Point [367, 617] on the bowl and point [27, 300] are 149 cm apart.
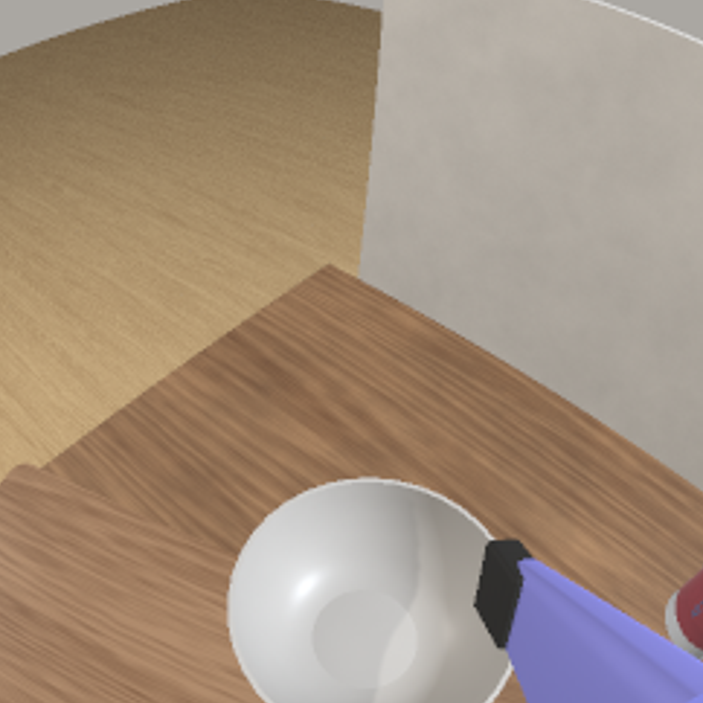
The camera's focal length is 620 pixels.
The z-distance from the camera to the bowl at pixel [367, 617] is 33 cm.
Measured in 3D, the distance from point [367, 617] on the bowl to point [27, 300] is 149 cm.
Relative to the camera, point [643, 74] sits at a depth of 37 cm.
